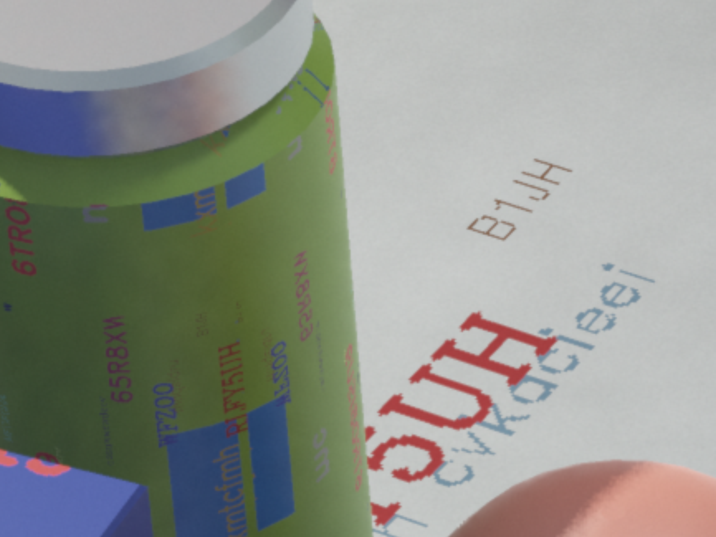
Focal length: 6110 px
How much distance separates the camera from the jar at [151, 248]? 854 millimetres
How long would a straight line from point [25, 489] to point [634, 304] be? 189 millimetres
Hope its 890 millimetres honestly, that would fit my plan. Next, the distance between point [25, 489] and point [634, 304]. 189 millimetres
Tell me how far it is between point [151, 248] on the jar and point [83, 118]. 23 millimetres
